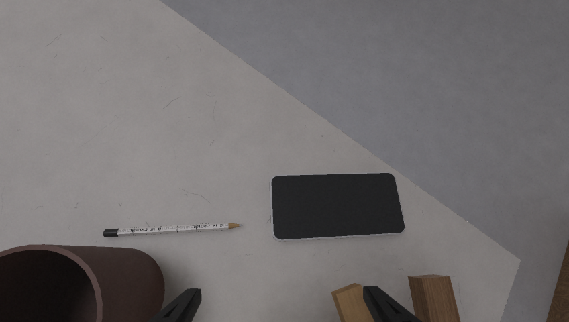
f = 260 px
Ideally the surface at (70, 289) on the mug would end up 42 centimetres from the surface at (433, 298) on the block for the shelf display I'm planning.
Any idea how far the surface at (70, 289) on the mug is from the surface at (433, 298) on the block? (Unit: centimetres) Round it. 35 centimetres
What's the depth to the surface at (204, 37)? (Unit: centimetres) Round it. 36 centimetres
